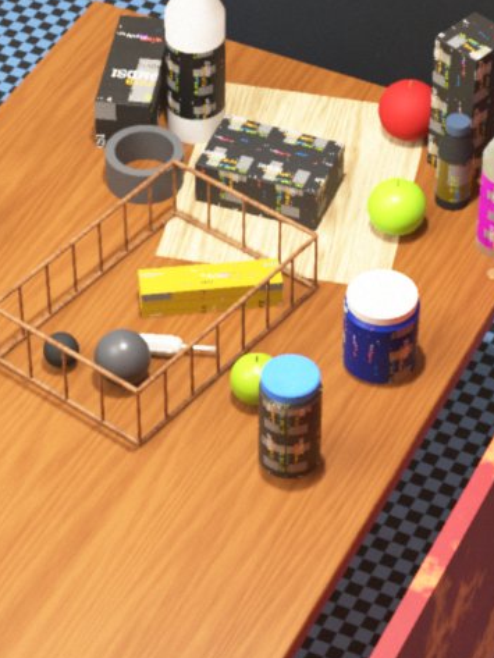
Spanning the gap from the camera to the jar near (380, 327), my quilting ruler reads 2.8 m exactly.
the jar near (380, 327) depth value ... 2.8 m.
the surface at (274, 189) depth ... 3 m.
